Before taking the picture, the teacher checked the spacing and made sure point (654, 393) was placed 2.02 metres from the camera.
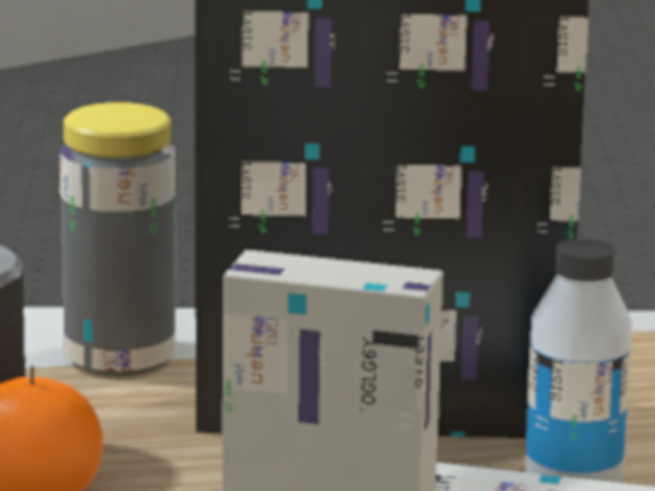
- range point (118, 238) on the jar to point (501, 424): 0.31 metres
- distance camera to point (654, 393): 2.02 metres
